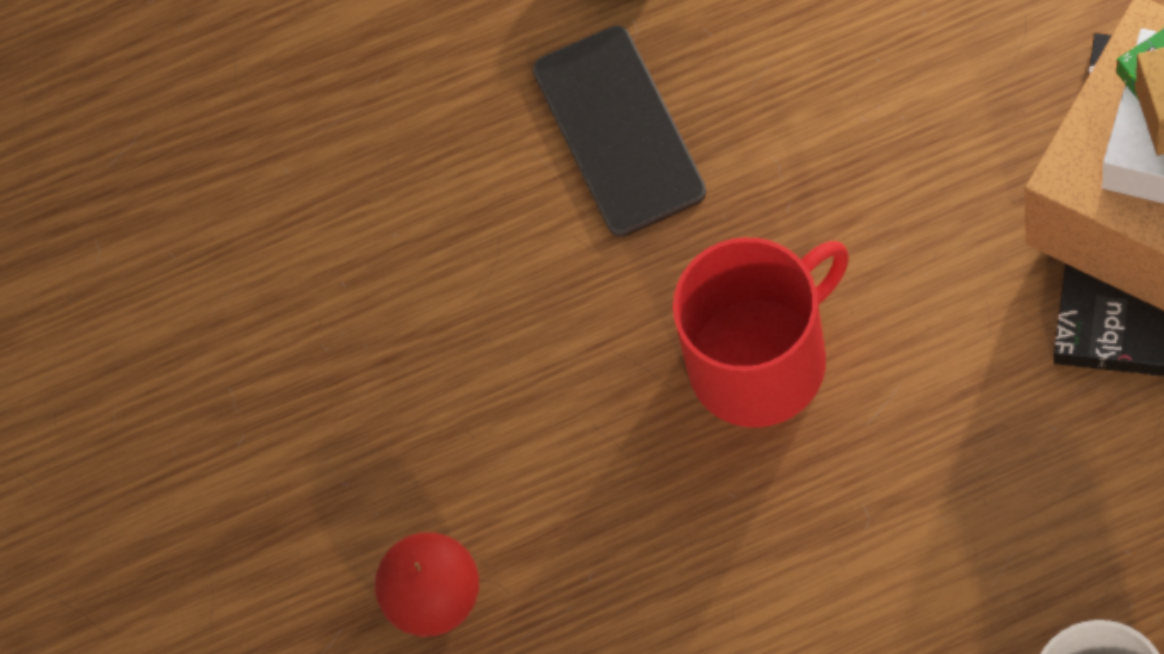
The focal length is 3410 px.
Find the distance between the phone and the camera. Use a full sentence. In camera coordinates, the phone has a depth of 231 cm.
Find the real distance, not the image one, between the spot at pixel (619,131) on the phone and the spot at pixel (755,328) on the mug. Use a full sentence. The distance from the spot at pixel (619,131) on the phone to the spot at pixel (755,328) on the mug is 17 cm.
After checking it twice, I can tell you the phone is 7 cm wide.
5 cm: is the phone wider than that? Yes
